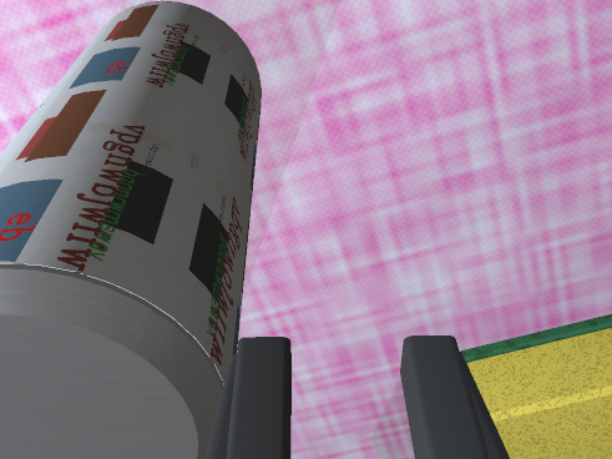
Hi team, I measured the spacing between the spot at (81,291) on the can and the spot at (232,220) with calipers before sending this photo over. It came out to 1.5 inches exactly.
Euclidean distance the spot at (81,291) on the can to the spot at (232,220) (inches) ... 1.5
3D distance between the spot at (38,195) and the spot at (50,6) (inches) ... 4
